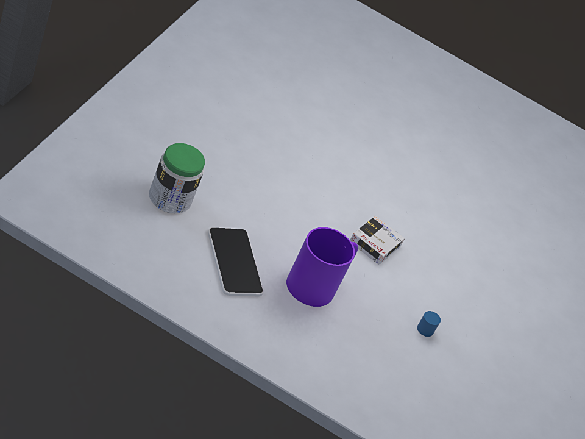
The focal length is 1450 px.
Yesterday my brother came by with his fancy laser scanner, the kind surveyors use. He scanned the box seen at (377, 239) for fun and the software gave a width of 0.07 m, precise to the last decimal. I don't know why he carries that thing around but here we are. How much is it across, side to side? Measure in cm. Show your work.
True span = 7.0 cm (your figure)
So the width is 7.0 cm.
